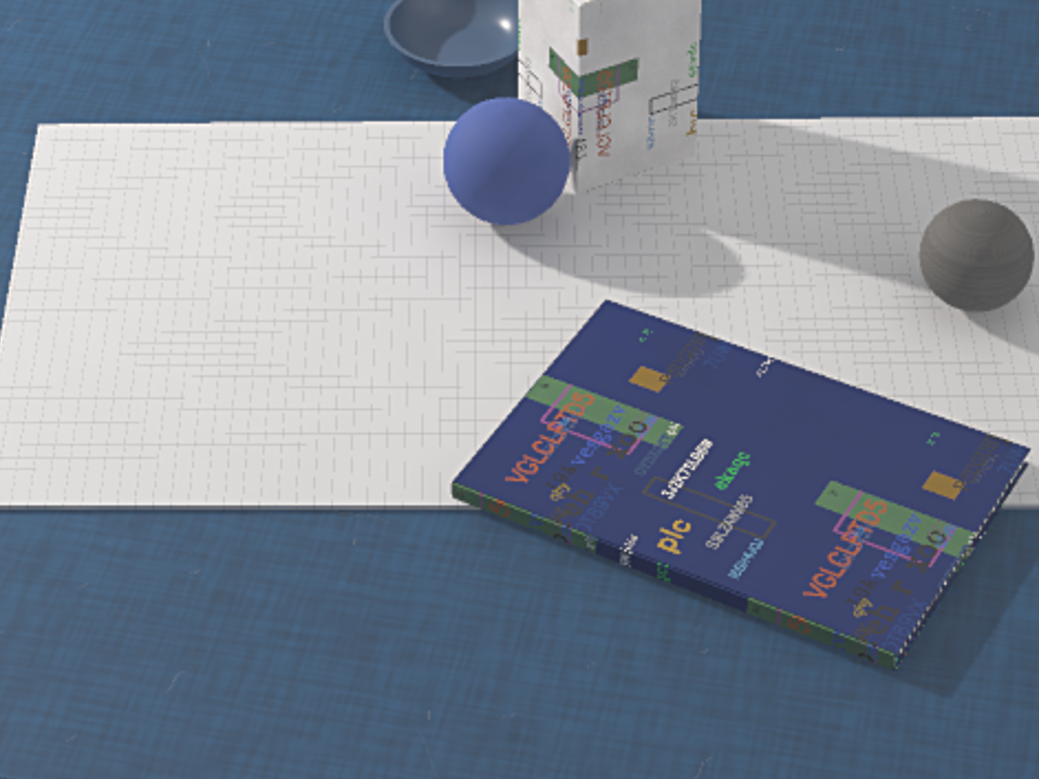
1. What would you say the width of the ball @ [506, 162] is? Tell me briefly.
I'd put it at 0.2 feet.
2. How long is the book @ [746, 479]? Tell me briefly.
About 0.7 feet.
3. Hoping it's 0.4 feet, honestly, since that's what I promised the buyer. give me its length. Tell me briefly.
Estimated 0.7 feet.
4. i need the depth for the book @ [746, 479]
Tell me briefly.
5 feet from the camera.
